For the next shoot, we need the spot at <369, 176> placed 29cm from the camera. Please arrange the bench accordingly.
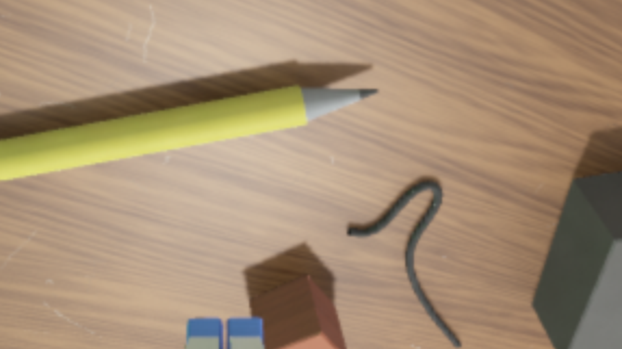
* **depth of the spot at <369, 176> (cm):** 25.8
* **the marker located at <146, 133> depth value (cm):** 20.6
